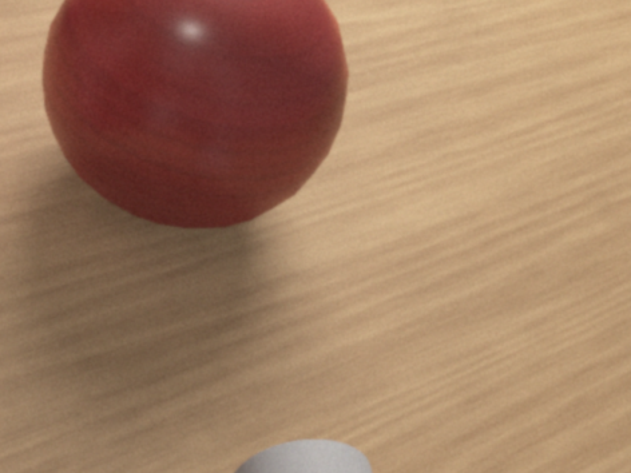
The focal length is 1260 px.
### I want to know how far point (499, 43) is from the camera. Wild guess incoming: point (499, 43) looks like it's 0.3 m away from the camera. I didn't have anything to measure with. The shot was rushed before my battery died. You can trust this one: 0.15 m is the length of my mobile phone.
0.49 m.

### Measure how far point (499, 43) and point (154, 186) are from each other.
0.21 m.

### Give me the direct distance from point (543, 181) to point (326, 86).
0.13 m.

